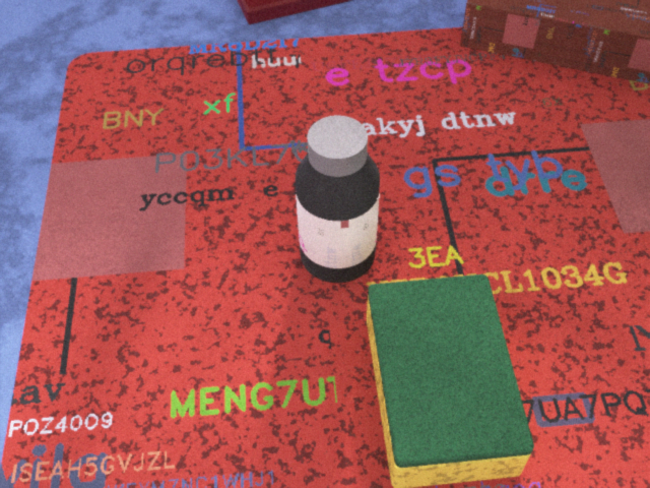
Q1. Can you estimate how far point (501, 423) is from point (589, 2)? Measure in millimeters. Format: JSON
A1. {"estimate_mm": 326}

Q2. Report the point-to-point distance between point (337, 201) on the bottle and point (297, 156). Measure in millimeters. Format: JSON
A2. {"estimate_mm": 124}

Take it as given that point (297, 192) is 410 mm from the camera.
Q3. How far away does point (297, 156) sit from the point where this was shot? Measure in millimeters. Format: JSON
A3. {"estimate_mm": 510}

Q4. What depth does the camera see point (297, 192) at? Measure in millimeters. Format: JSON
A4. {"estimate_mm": 410}

